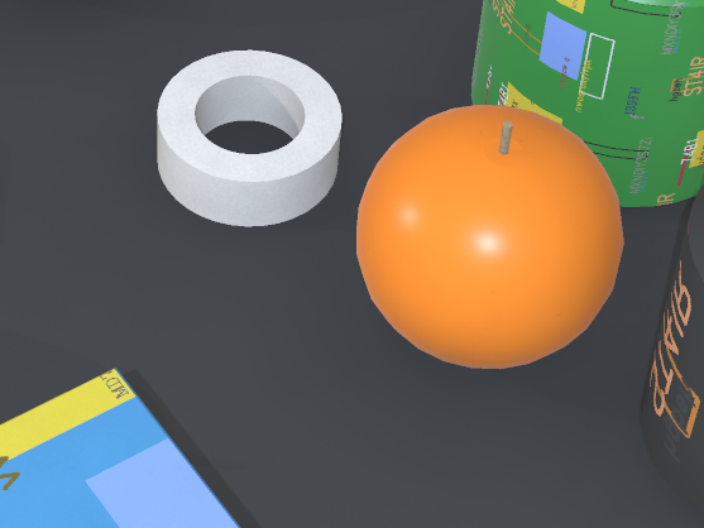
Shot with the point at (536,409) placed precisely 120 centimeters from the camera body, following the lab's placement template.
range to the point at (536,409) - 120 centimeters
